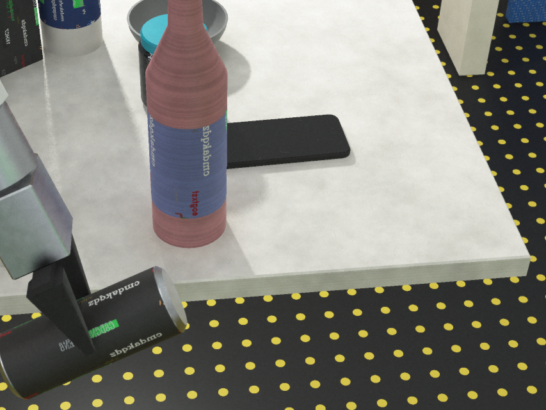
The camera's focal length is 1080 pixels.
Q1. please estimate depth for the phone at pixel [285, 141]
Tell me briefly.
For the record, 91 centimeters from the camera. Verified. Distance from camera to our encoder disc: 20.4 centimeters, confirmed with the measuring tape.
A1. You said it's 91 centimeters.

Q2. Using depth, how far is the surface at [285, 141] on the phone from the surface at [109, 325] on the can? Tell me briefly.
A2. 36.9 centimeters

